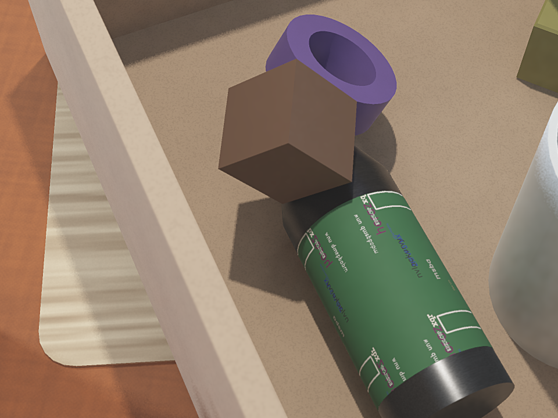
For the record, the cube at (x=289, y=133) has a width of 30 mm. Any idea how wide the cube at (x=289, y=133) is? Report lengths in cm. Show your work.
True size ≈ 3.0 cm (from the question)
There's nothing to calculate: the width is 3.0 cm.
